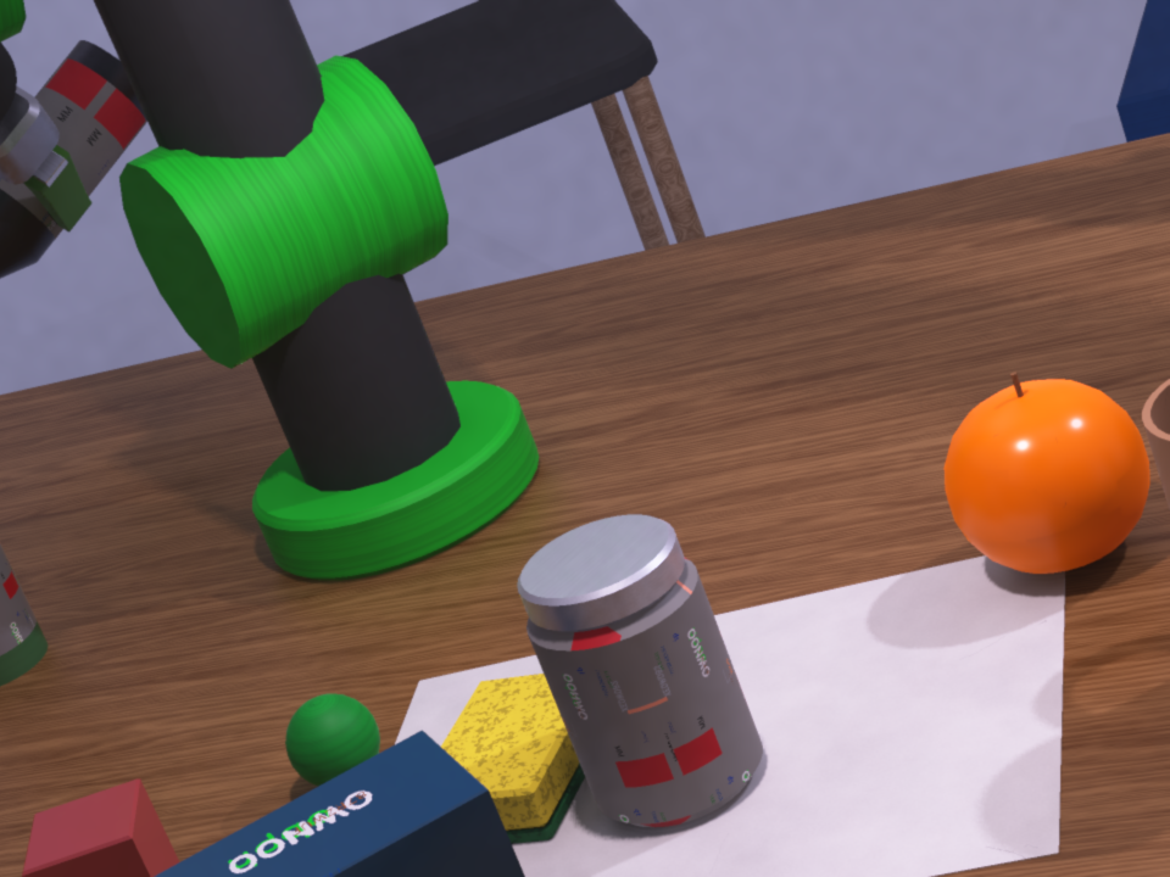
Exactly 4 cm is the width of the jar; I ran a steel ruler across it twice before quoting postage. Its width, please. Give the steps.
Actual size: about 4.0 cm (your figure)
Answer: 4.0 cm
